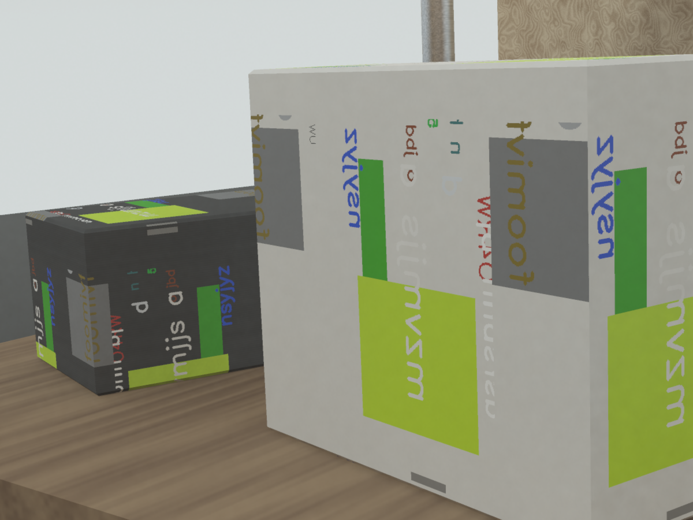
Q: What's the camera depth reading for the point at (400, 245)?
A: Approximately 20.1 centimeters
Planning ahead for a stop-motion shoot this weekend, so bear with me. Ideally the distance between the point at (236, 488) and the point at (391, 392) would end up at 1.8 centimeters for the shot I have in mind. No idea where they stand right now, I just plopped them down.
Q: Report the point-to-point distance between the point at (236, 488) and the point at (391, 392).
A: Approximately 3.1 centimeters
